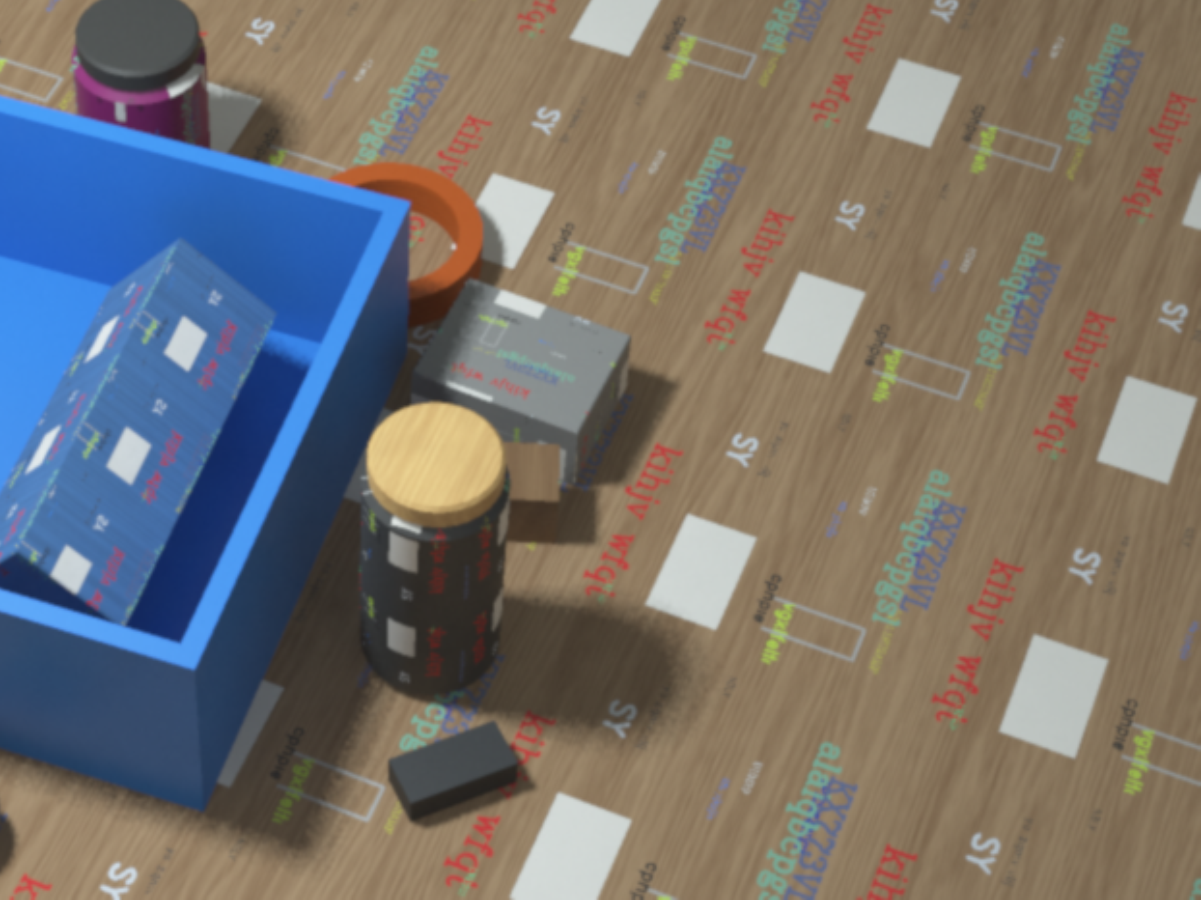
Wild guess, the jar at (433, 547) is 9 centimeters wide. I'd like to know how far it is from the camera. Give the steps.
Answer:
True size ≈ 6.6 cm
Edge pixels: (362, 548), (505, 550)
Apparent size = √((505 - 362)² + (550 - 548)²) = 143 px
Focal length ≈ 3040 px
Distance = focal length × true size / apparent size = 3040 × 6.6 / 143 = 140.3 cm
